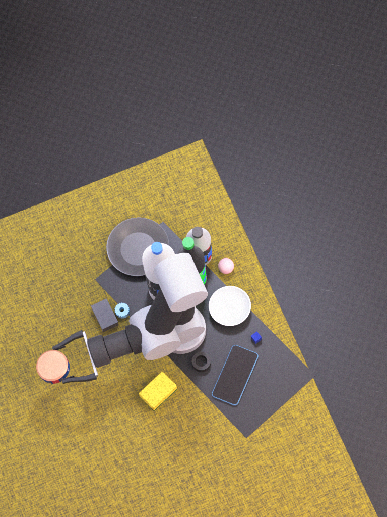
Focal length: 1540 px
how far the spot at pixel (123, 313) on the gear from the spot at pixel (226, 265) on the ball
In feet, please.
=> 1
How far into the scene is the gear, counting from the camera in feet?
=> 14
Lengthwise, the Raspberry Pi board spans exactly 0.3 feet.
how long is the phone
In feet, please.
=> 0.5
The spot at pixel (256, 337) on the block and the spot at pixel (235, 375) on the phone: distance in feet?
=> 0.4
